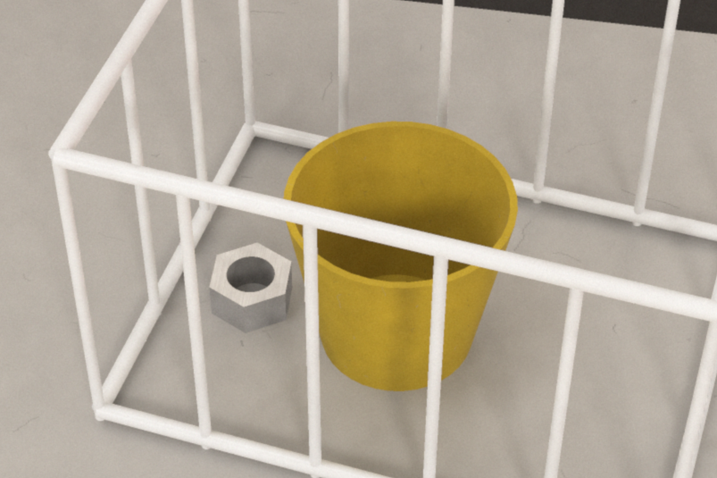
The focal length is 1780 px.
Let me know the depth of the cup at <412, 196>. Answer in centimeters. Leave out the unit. 74.2
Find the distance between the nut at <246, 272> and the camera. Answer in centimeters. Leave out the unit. 76.4
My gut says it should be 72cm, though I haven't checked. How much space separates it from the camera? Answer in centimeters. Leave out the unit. 76.4
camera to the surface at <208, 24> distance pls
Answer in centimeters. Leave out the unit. 88.9
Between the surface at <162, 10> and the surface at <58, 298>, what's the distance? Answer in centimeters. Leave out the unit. 19.7
